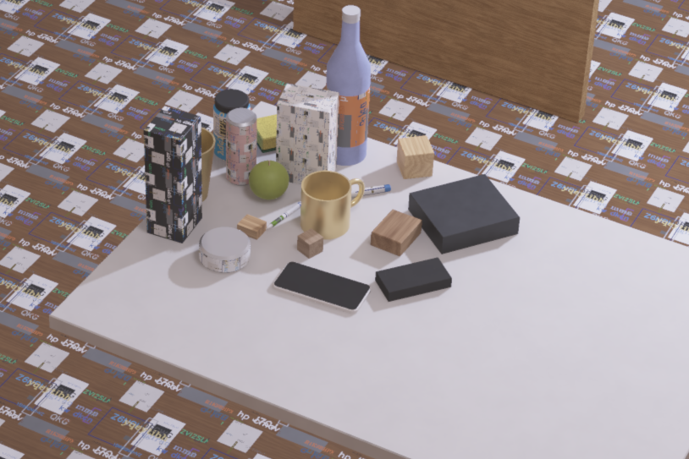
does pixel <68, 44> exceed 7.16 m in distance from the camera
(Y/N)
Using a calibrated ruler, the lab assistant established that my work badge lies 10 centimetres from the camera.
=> N
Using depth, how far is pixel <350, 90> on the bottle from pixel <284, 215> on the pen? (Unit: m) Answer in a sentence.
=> Measured point to point, pixel <350, 90> on the bottle and pixel <284, 215> on the pen are 0.24 m apart.
